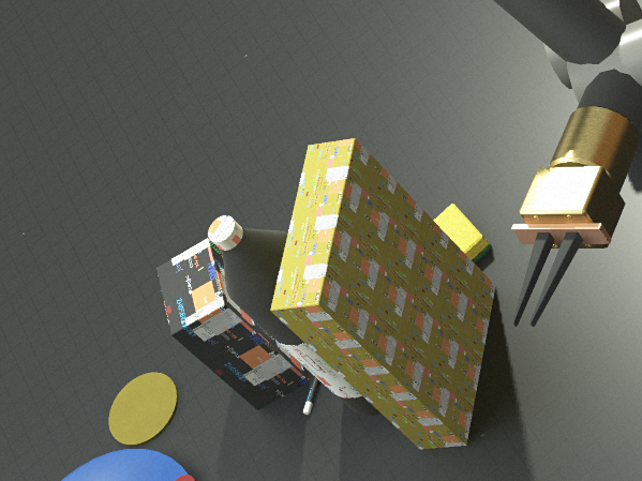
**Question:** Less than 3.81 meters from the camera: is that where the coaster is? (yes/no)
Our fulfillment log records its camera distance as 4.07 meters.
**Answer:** No.

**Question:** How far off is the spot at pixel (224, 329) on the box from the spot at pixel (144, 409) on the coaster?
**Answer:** 0.31 meters.

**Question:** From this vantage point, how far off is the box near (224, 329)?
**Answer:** 3.82 meters.

